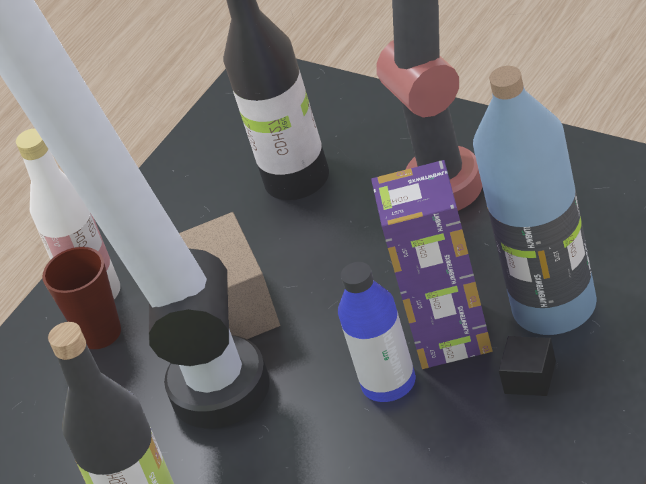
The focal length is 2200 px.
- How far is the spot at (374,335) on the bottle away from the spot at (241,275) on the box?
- about 0.6 feet
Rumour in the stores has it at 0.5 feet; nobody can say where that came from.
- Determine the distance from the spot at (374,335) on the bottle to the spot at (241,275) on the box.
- about 0.6 feet
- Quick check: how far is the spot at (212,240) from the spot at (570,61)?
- about 4.4 feet
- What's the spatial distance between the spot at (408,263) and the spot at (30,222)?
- about 4.9 feet
